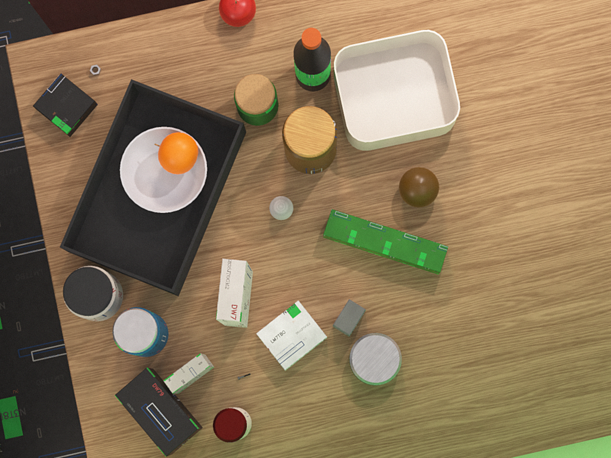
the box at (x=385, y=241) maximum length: 0.7 ft
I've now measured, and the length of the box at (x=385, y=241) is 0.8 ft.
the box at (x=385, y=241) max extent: 0.8 ft
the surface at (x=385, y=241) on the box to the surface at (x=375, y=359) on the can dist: 0.8 ft
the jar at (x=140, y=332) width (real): 0.3 ft
